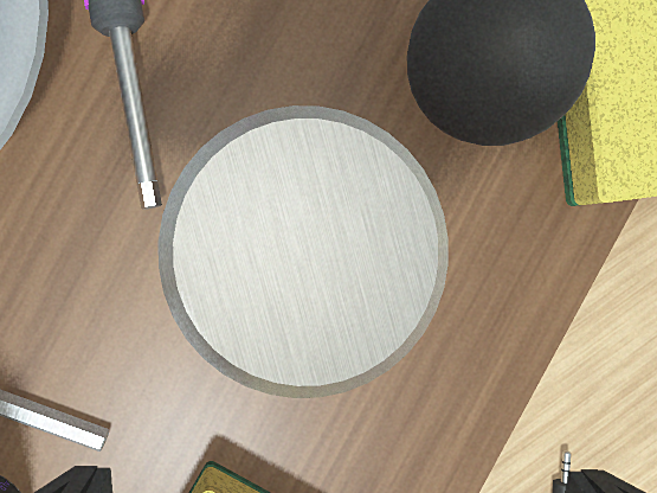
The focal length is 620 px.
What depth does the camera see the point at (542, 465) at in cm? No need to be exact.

about 28 centimetres

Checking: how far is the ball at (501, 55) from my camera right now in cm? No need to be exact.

about 21 centimetres

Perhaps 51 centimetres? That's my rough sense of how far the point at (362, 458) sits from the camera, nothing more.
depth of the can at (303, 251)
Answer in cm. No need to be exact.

about 15 centimetres

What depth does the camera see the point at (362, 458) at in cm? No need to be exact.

about 27 centimetres

